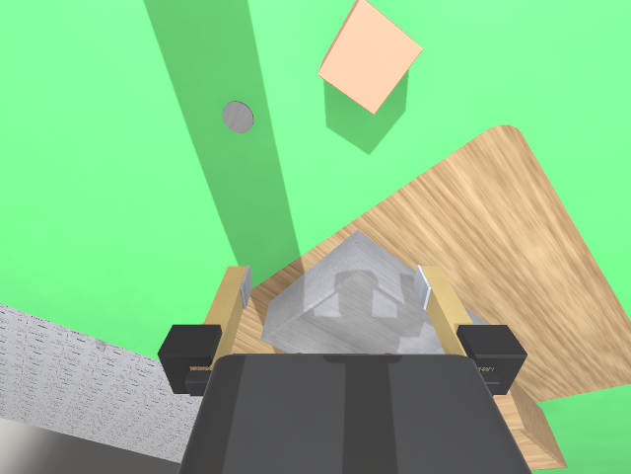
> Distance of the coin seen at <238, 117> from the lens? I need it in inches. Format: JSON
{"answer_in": 8.1}
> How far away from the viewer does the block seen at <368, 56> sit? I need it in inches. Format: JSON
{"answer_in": 5.8}
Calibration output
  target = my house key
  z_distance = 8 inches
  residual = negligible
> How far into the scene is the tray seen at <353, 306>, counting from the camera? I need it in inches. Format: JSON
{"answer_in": 13}
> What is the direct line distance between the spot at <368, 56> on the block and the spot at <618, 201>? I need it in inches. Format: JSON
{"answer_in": 8.9}
